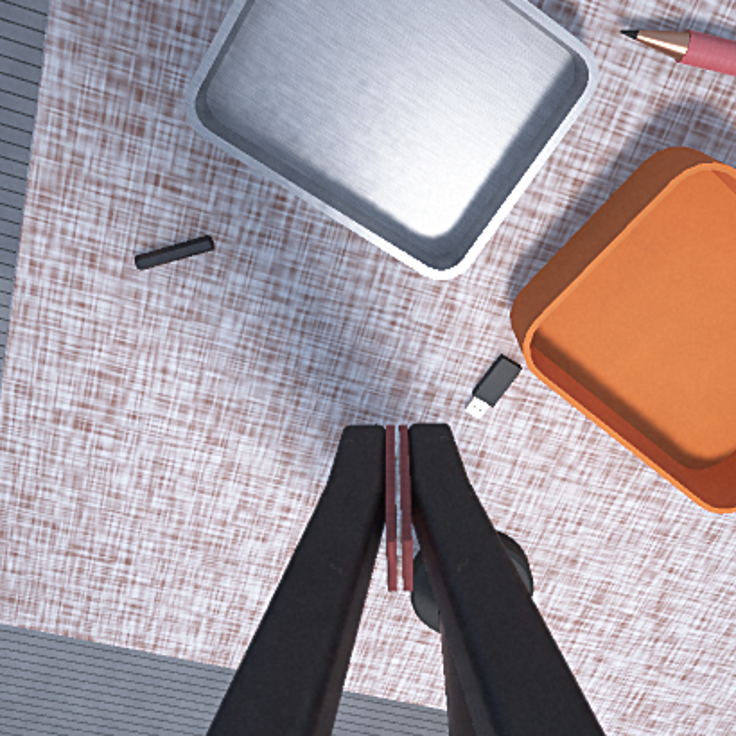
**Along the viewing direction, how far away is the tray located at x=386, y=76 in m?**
About 0.403 metres

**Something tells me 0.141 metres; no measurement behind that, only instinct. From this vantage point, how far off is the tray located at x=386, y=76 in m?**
About 0.403 metres

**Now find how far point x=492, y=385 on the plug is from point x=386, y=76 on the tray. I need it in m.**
About 0.201 metres

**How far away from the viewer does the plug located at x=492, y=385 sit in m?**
About 0.484 metres

